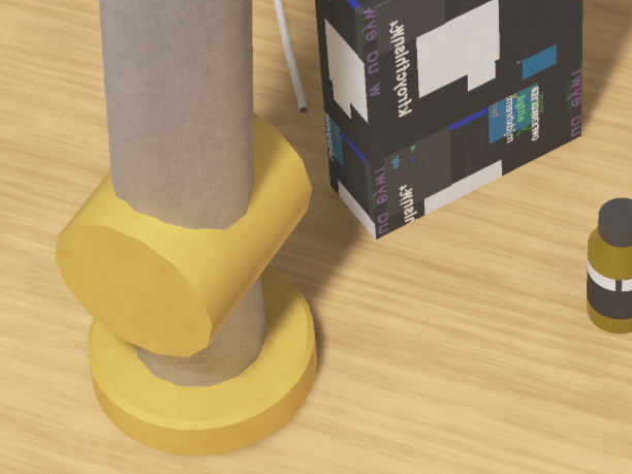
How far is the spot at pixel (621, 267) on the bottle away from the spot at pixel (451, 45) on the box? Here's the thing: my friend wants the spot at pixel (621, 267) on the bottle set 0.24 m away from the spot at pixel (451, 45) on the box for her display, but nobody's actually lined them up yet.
Roughly 0.18 m
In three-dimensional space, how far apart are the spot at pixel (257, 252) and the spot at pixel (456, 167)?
Roughly 0.24 m
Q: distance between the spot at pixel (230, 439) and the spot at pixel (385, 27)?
Roughly 0.27 m
